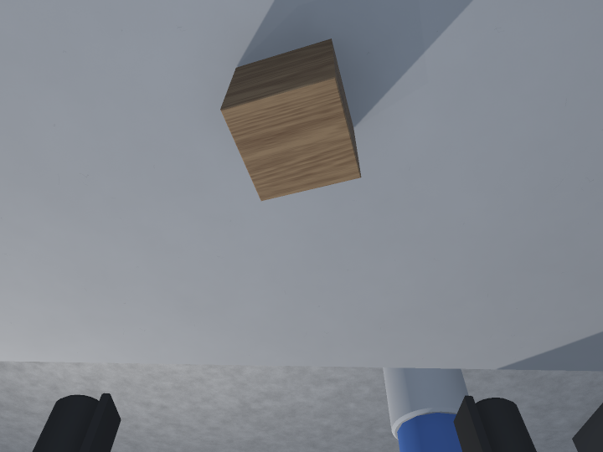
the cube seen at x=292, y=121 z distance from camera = 20.5cm.
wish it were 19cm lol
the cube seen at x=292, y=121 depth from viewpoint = 20.5cm.
